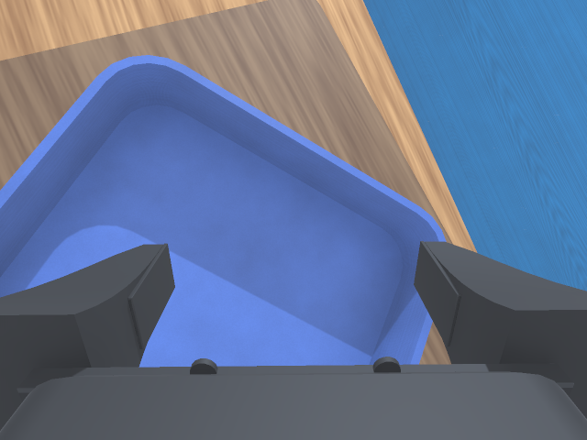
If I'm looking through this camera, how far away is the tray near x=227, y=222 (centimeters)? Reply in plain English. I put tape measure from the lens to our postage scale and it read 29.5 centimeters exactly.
Close to 24.5 cm.
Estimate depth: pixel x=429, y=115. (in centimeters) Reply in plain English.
It's roughly 70.7 cm from the lens.
